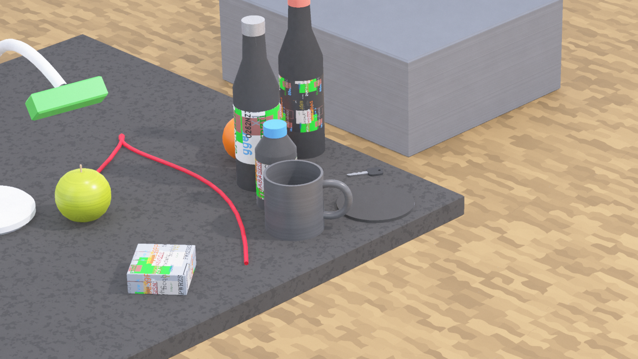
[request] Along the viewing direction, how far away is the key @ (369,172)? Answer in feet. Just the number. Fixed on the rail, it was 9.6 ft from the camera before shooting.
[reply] 9.6
